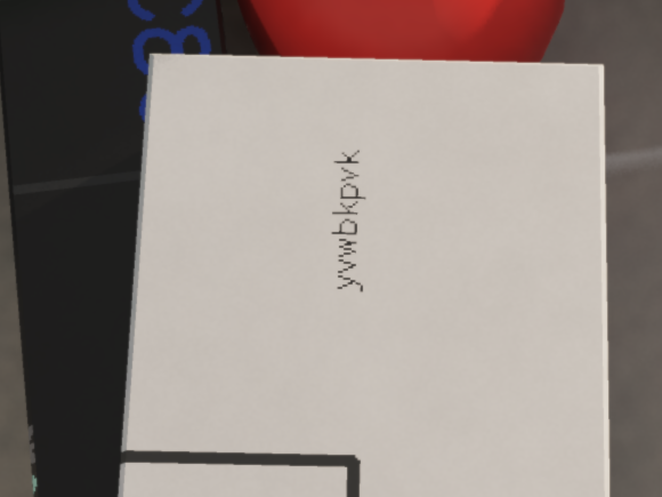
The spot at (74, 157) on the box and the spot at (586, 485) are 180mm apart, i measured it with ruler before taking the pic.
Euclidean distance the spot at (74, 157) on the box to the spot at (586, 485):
180mm
